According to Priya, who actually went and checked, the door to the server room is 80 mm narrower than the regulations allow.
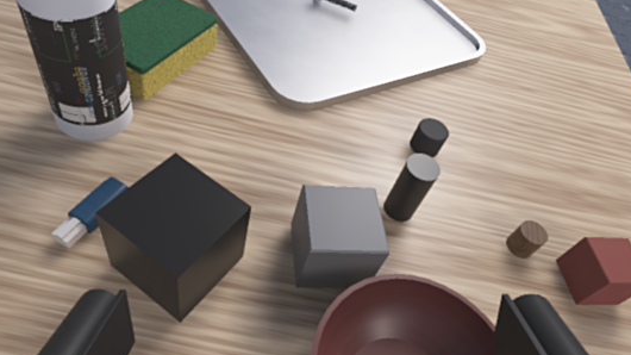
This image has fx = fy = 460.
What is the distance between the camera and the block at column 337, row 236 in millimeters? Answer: The camera is 265 mm from the block at column 337, row 236.
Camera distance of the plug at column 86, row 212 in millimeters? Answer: 278 mm, roughly.
